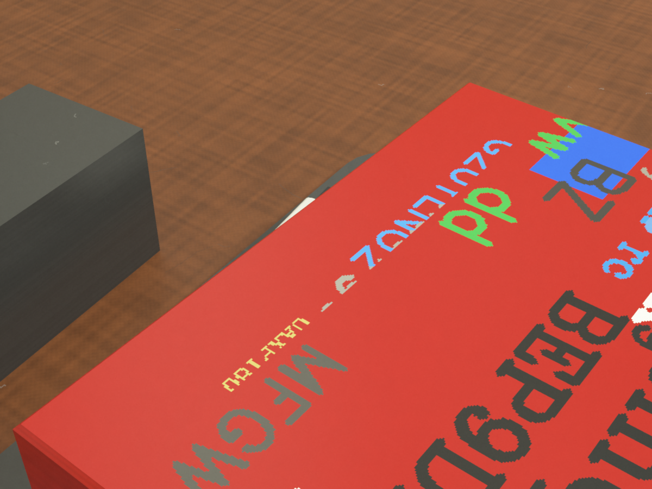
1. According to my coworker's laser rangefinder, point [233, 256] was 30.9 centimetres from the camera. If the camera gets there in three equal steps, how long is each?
Going by the figure you gave, it's 10.3 centimetres.
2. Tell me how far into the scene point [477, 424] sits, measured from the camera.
12.7 centimetres from the camera.
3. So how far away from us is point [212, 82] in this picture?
Depth: 39.3 centimetres.
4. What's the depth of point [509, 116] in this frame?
18.6 centimetres from the camera.
